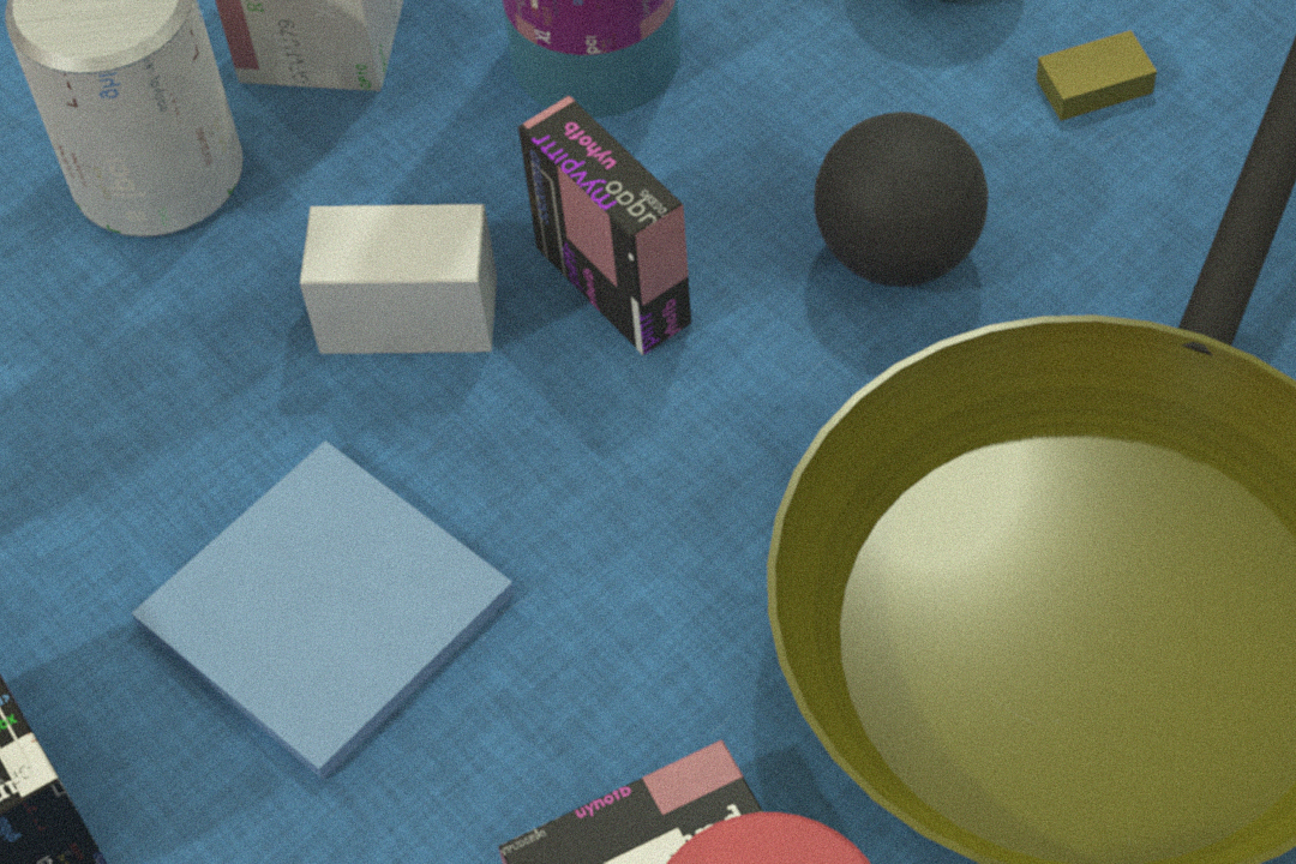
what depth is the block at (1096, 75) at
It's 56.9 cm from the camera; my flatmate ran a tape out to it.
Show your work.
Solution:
Distance from the camera ≈ 56.9 cm (your figure)
No estimate is needed, so the answer is 56.9 cm.
